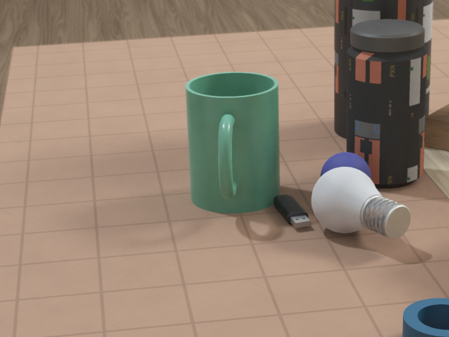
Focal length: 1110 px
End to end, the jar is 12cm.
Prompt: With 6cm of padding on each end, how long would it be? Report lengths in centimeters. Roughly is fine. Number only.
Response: 24

